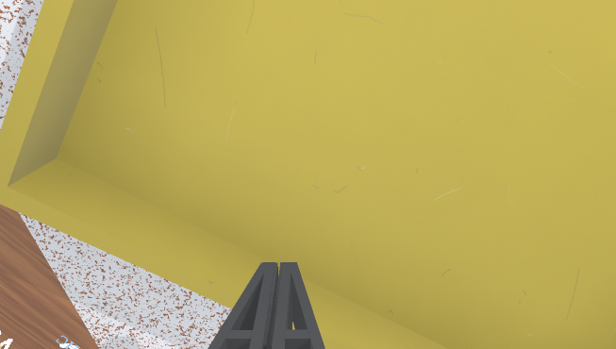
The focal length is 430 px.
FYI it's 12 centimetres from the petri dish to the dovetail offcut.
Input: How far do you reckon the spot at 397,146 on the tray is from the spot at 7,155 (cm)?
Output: 12
